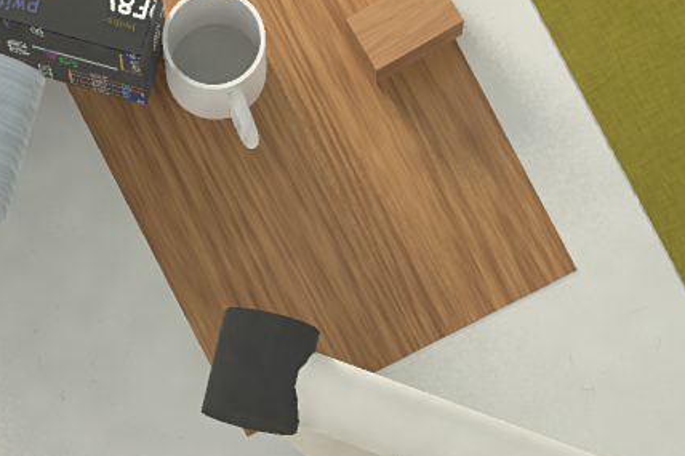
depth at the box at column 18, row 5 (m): 4.04
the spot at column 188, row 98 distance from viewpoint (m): 4.15
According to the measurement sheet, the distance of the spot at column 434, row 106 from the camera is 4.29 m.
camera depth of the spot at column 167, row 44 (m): 4.2
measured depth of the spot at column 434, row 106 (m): 4.29
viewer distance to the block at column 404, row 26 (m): 4.25
